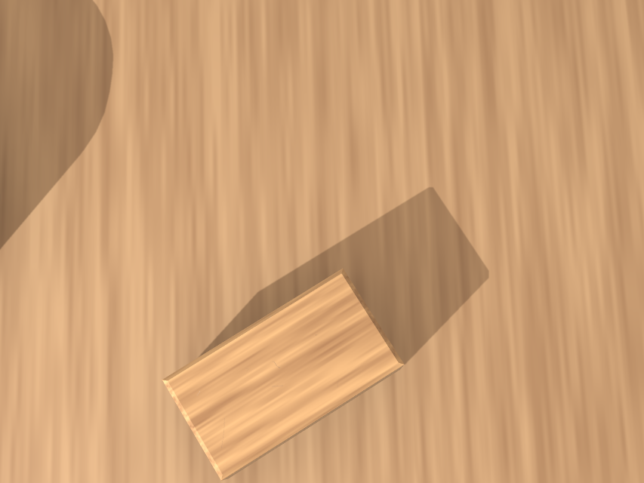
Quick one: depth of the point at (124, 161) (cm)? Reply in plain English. About 35.3cm.
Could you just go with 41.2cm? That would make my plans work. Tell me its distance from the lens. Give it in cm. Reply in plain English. Depth: 35.3cm.
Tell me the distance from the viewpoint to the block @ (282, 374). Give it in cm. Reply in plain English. Maybe 31.3cm.
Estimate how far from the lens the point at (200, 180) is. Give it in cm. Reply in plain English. That's 35.1cm.
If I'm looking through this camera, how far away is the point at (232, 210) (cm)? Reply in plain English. Depth: 34.9cm.
